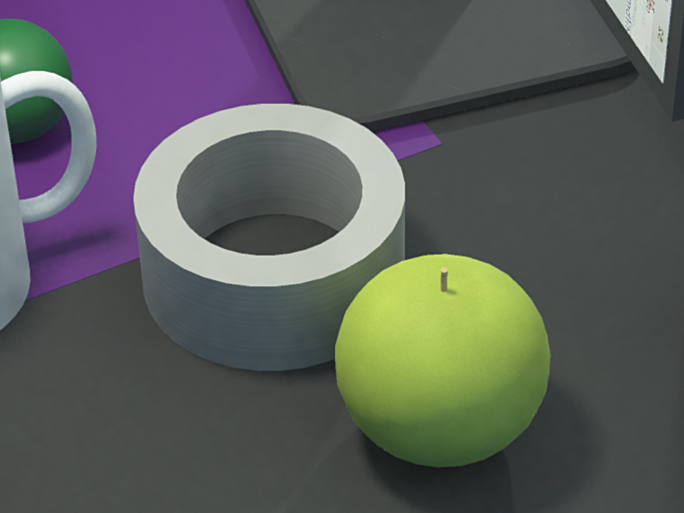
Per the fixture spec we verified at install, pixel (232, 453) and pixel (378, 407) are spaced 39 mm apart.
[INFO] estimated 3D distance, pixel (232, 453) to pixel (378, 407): 39 mm
